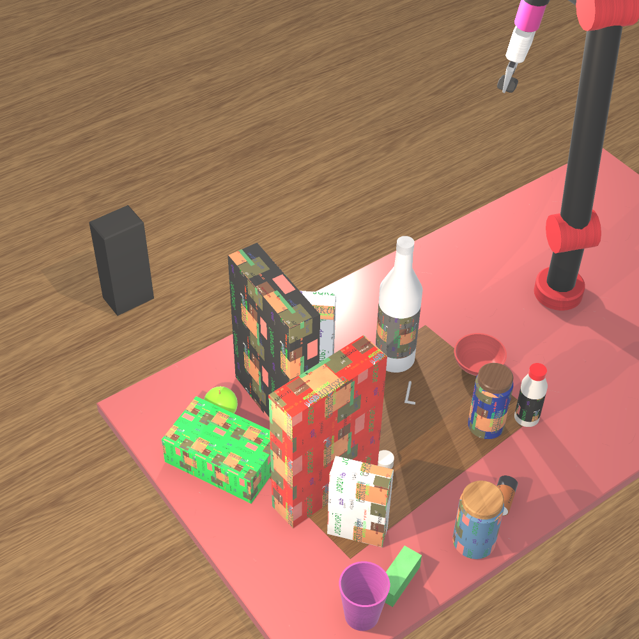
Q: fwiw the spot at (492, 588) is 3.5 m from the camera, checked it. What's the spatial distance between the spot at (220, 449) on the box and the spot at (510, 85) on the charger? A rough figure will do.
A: I get 1.2 m.
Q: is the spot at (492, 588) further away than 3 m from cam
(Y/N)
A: Y
